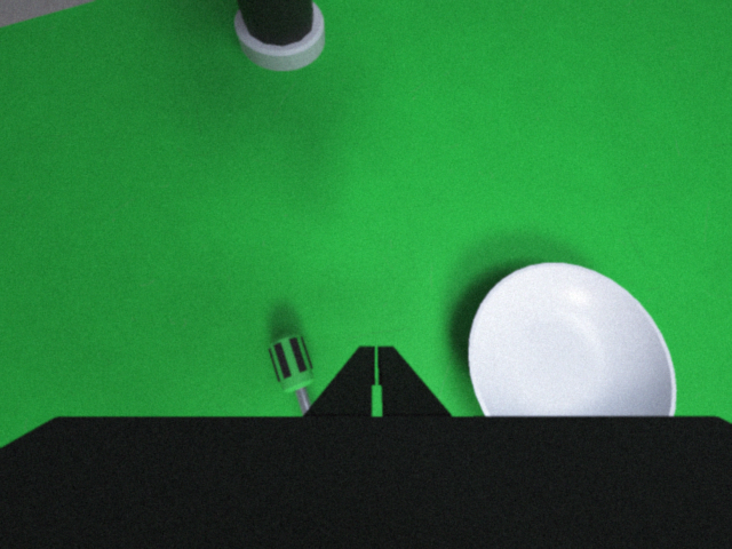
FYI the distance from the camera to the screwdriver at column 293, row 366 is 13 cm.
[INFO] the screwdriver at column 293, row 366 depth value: 13 cm
